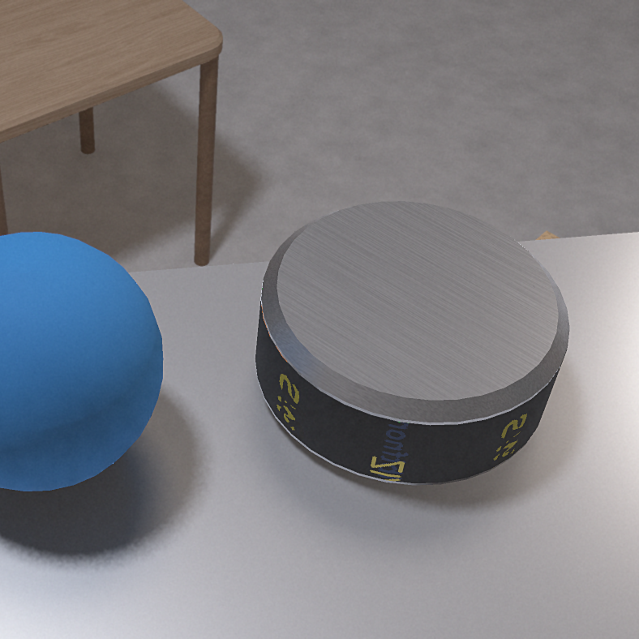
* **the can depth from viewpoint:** 31 centimeters
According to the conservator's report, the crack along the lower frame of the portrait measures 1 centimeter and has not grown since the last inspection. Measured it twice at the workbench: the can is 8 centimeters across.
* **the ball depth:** 27 centimeters
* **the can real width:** 8 centimeters
